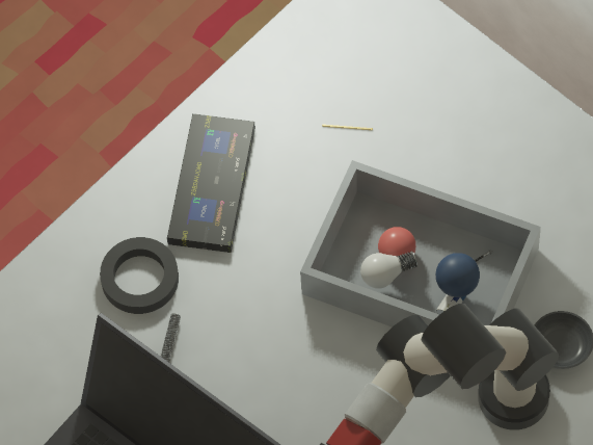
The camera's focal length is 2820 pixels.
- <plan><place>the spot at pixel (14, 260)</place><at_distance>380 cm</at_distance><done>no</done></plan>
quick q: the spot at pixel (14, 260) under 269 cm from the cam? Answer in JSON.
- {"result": false}
